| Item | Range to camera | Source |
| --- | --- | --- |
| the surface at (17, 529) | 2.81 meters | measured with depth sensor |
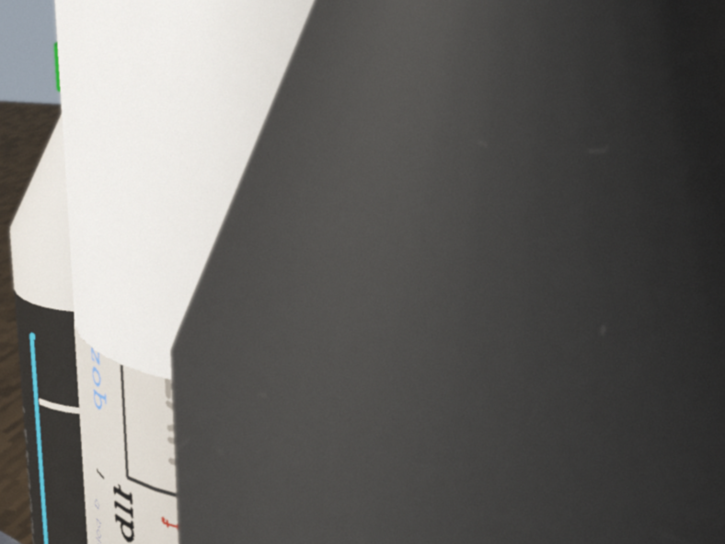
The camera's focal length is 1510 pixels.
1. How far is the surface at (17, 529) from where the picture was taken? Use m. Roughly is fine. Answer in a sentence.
That's 2.81 meters.
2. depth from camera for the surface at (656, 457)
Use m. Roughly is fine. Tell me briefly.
0.17 meters from the camera.
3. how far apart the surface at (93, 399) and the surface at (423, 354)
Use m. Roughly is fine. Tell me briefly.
Straight line: 0.17 meters.
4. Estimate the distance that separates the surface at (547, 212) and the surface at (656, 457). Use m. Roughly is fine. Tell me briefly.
Straight line: 0.03 meters.
